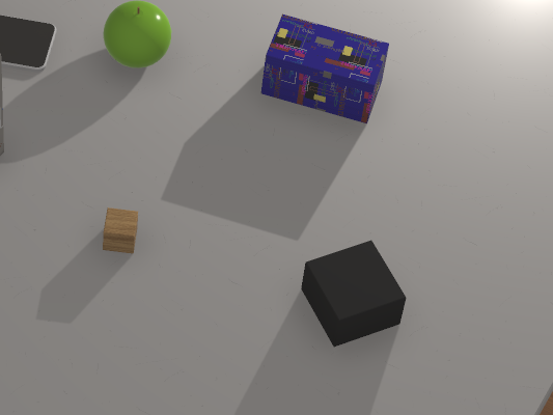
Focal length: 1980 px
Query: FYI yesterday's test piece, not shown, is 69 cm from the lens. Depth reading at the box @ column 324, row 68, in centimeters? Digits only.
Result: 227
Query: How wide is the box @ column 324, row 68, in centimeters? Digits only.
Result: 14
